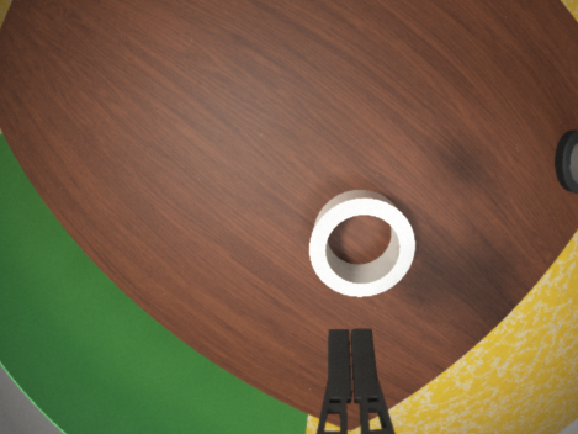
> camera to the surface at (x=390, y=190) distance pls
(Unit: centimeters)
28.6
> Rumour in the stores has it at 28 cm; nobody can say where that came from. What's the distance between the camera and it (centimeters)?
28.6
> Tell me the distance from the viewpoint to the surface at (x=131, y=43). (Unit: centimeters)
28.7
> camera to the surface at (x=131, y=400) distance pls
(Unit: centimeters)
39.1
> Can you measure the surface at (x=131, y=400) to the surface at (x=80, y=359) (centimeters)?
12.8
